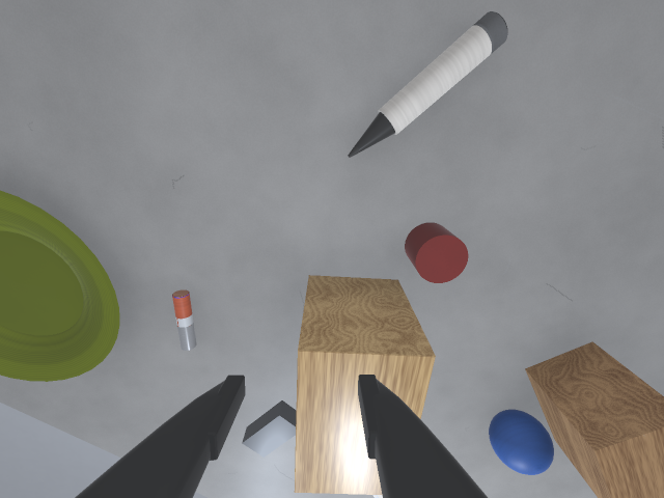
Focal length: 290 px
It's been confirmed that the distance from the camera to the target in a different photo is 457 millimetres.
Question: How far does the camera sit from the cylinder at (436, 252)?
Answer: approximately 165 millimetres

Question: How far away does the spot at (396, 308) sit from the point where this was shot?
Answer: approximately 164 millimetres

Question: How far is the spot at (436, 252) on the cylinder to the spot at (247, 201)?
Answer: approximately 117 millimetres

